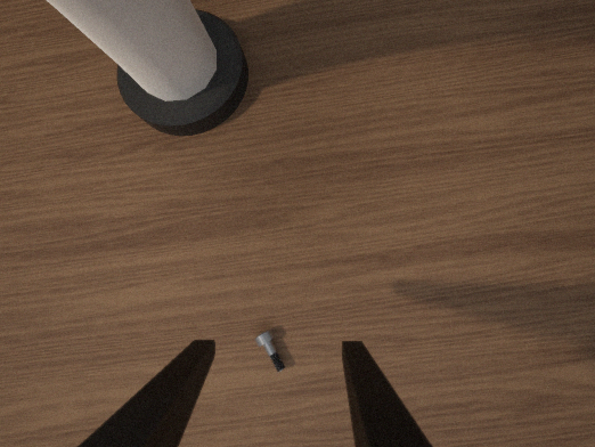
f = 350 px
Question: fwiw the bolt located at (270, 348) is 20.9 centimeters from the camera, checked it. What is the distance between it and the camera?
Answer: The camera is 20.9 centimeters from the bolt located at (270, 348).

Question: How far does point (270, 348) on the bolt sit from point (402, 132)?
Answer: I get 16 centimeters.

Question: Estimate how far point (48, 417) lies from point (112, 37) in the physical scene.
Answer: 22.5 centimeters

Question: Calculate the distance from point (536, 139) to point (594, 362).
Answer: Straight line: 13.5 centimeters.

